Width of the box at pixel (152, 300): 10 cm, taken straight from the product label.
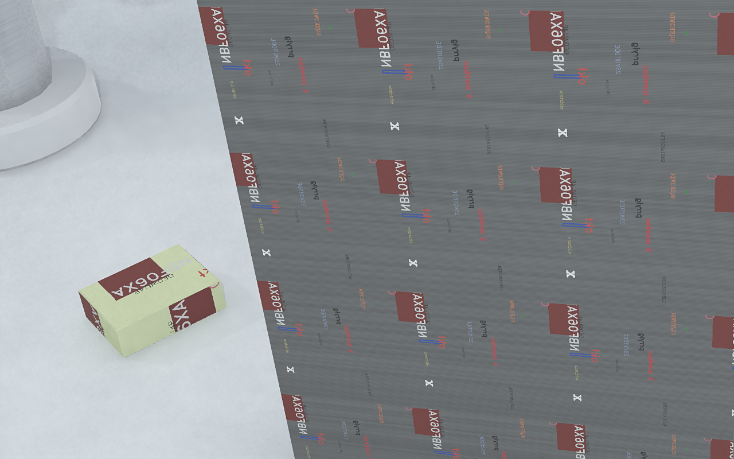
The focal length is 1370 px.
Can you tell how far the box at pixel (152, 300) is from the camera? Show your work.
Real size = 10.0 cm (from the question)
Opposite edges: (95, 327), (208, 271)
Apparent size = √((208 - 95)² + (327 - 271)²) = 126 px
Depth = focal length × real size / apparent size = 1370 × 10.0 / 126 = 108.7 cm
